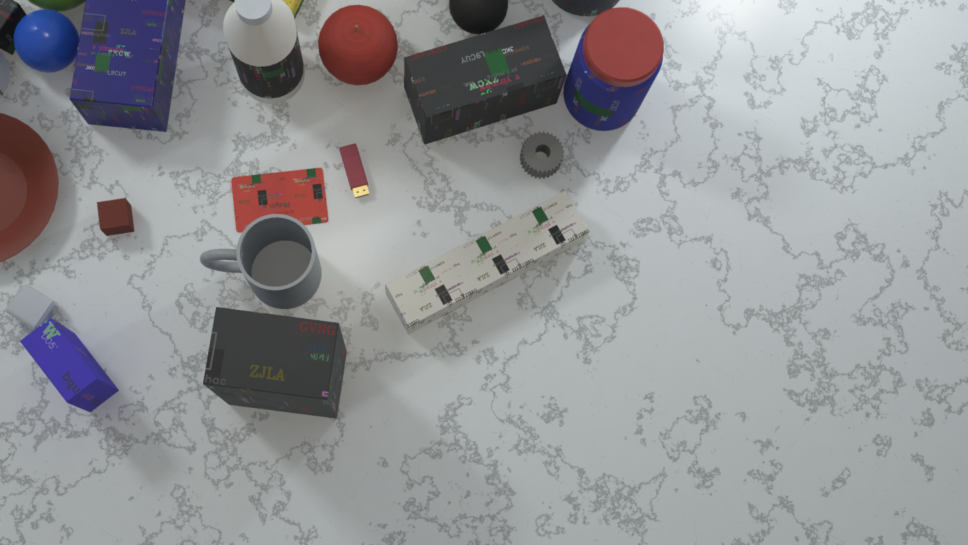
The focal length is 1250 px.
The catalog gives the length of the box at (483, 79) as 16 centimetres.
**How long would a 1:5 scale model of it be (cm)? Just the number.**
3.2

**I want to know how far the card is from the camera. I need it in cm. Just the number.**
130.6

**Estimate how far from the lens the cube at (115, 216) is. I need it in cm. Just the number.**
126.2

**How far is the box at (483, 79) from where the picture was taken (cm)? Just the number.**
125.8

